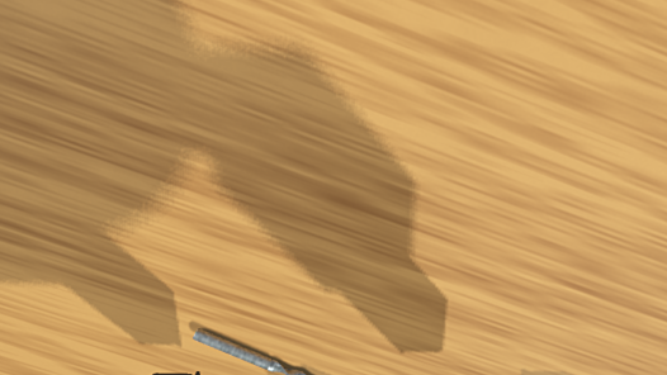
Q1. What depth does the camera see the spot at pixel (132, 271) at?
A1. The distance between the lens and the spot at pixel (132, 271) is 12.8 cm.

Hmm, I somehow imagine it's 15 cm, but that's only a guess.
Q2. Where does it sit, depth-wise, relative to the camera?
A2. The depth of the spot at pixel (132, 271) is 12.8 cm.

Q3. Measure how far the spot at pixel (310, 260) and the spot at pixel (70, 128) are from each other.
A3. The segment joining the spot at pixel (310, 260) and the spot at pixel (70, 128) has a length of 6.3 cm.

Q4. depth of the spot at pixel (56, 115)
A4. In camera coordinates, the spot at pixel (56, 115) has a depth of 11.5 cm.

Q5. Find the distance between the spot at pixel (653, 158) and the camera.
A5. Measured from the camera, the spot at pixel (653, 158) is 10.8 cm away.

